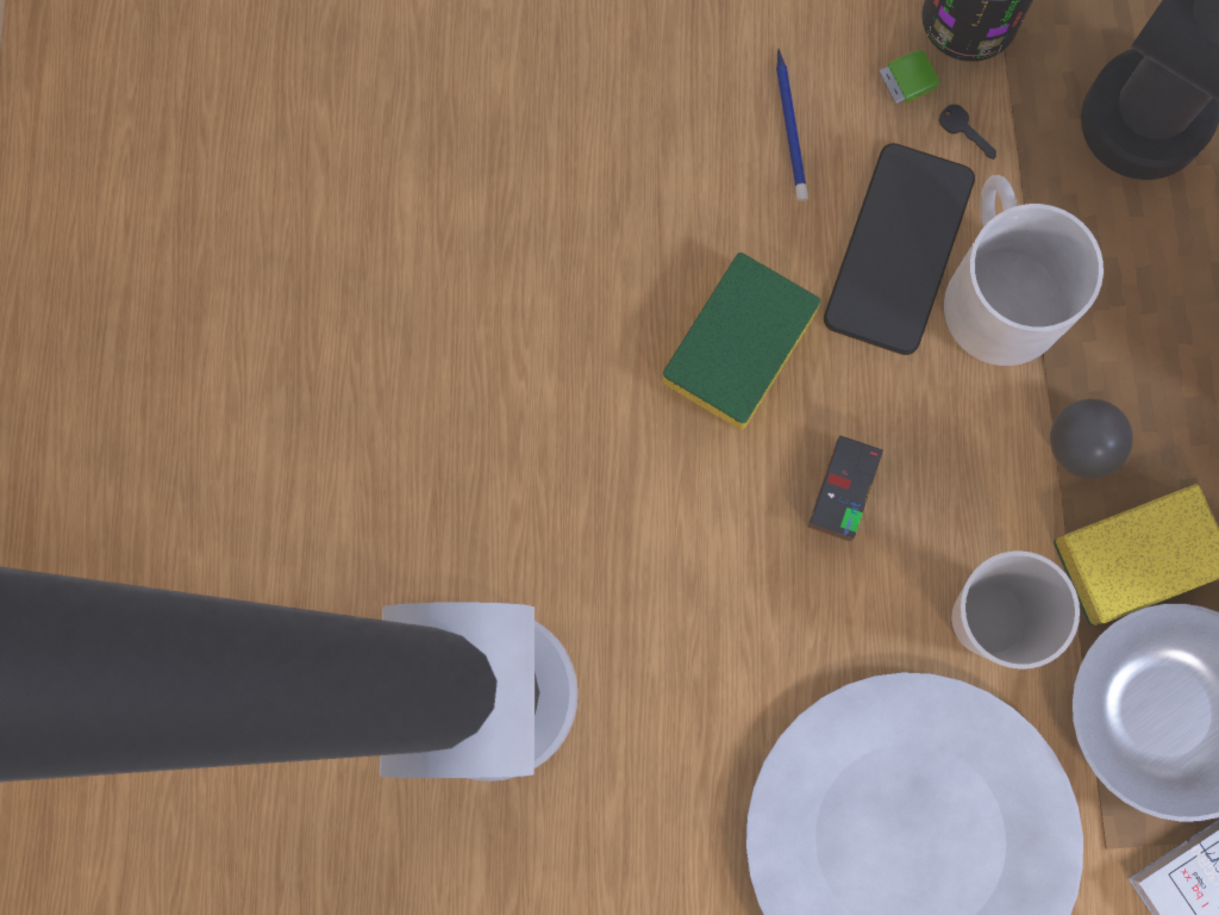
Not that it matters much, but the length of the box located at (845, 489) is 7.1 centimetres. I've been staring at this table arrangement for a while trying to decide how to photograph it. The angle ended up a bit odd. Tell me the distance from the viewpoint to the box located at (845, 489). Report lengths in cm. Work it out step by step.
Actual span = 7.1 cm (from the question)
Endpoints: (830, 534), (861, 442)
Span in the image = √((861 - 830)² + (534 - 442)²) = 97 px
Focal length ≈ 1570 px
Depth = focal length × actual span / span in the image = 1570 × 7.1 / 97 = 114.9 cm
